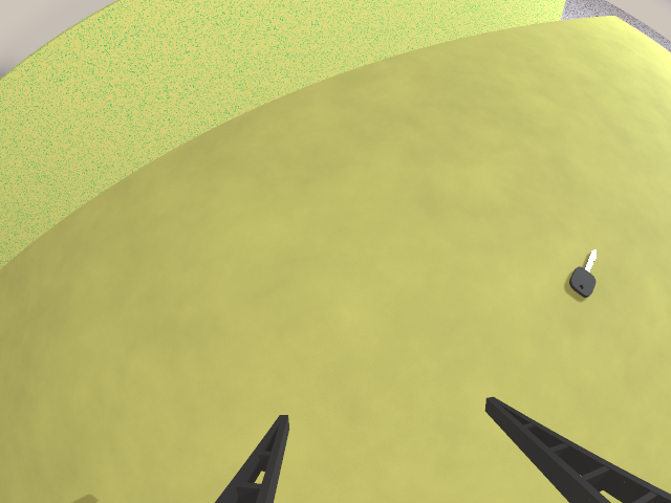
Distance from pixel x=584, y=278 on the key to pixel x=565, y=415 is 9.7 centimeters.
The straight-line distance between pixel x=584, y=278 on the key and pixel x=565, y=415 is 9.7 centimeters.
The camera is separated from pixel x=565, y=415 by 16.1 centimeters.
